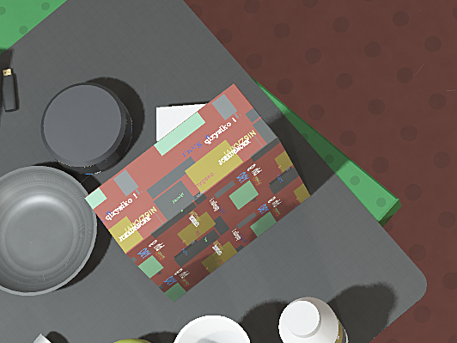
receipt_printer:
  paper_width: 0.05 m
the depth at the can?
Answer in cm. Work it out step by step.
Physical size ≈ 8.8 cm
Opposite edges: (54, 96), (119, 160)
Size in the image = √((119 − 54)² + (160 − 96)²) = 91 px
Focal length ≈ 1980 px
Depth = focal length × physical size ÷ size in the image = 1980 × 8.8 ÷ 91 = 191.5 cm
